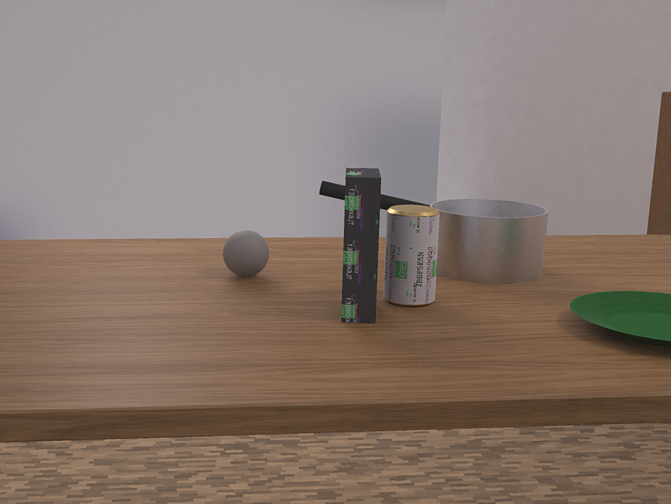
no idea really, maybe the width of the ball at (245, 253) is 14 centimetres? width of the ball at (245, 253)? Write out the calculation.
Distance ≈ 119.6 cm
Opposite edges: (223, 253), (268, 253)
Apparent size = 268 − 223 = 45 px
Focal length ≈ 850 px
Physical size = distance × apparent size / focal length = 119.6 × 45 / 850 = 6.3 cm
